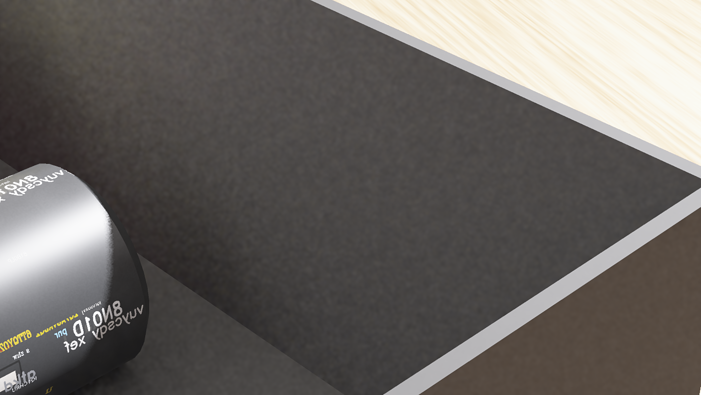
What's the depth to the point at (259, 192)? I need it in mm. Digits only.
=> 564
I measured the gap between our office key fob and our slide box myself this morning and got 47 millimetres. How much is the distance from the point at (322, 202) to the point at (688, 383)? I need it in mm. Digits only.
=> 163
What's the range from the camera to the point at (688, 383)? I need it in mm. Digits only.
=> 430
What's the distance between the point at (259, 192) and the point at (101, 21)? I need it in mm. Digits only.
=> 106
